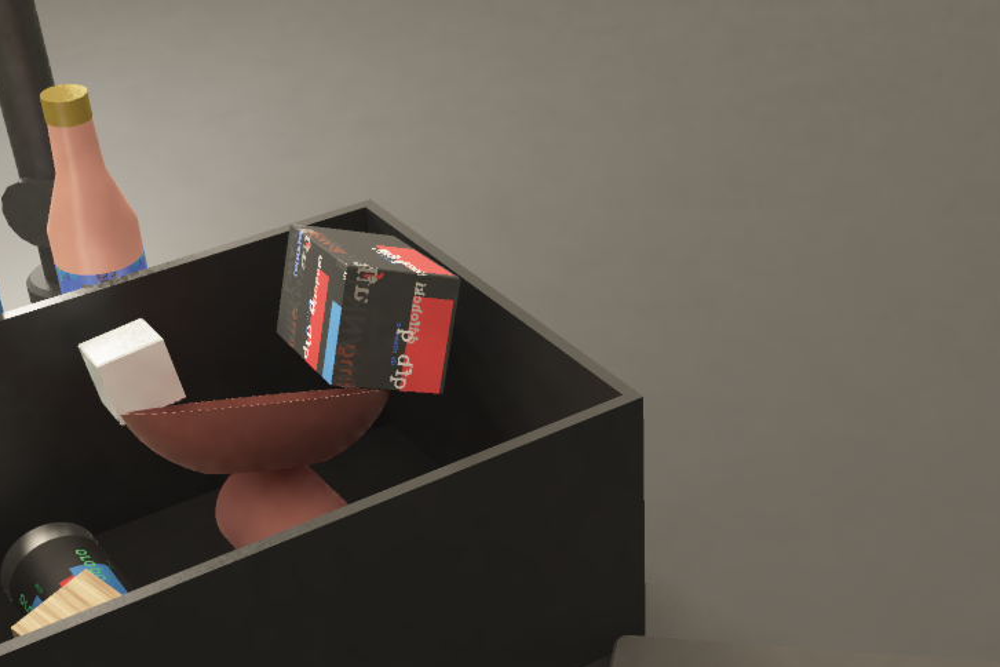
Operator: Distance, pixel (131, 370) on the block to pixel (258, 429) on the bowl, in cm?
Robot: 12.8
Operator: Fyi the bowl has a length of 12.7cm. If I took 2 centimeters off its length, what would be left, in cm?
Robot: 10.7
